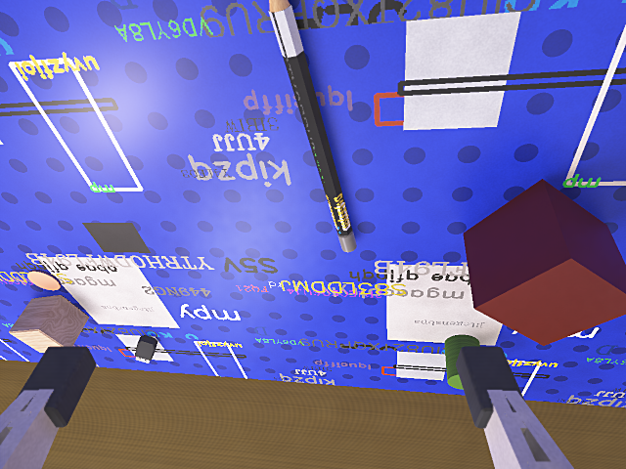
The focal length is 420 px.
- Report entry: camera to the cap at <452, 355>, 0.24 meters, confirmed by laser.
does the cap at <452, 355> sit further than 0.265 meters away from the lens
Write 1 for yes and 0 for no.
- 0
